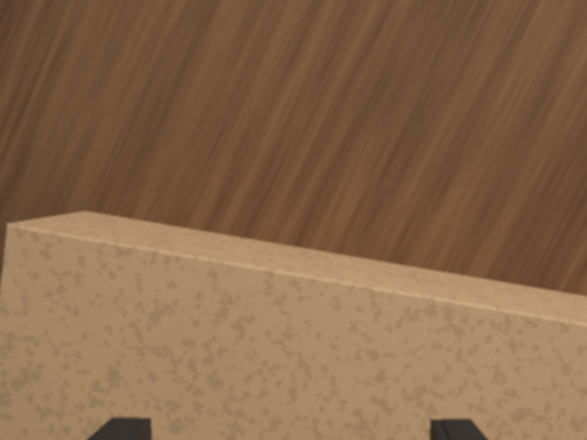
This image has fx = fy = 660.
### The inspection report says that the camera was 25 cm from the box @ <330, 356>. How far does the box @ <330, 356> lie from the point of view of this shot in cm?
25 cm.

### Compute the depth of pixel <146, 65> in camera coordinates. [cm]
Approximately 32.5 cm.

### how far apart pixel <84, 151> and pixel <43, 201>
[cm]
Approximately 3.3 cm.

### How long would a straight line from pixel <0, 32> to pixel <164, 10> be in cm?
Approximately 8.2 cm.

